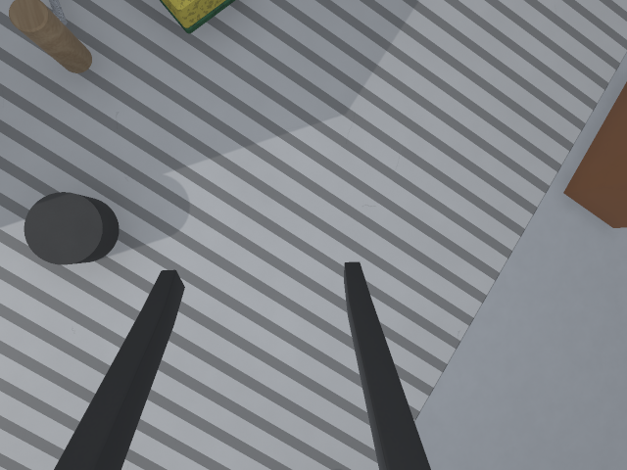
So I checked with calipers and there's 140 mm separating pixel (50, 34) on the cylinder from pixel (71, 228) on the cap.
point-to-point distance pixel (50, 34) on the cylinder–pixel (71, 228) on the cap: 140 mm
